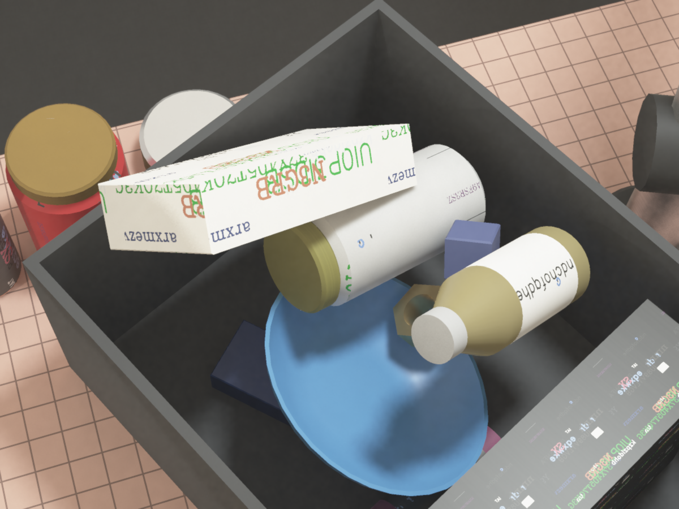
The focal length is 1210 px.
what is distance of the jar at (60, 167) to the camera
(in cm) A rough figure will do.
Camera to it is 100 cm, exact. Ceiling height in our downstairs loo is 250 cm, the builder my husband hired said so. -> It's 100 cm.
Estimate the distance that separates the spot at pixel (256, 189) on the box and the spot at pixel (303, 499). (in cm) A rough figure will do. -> 33 cm
